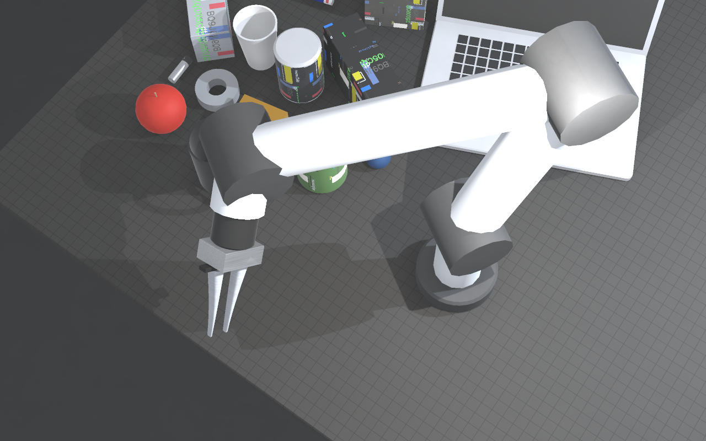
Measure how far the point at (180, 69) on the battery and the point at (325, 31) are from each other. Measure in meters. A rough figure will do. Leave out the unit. 0.26
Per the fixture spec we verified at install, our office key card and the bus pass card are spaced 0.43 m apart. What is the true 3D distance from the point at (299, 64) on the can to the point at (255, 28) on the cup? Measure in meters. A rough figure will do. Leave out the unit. 0.15
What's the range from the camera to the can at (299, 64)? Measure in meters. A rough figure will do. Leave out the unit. 1.46
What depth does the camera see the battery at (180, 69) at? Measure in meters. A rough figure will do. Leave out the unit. 1.57
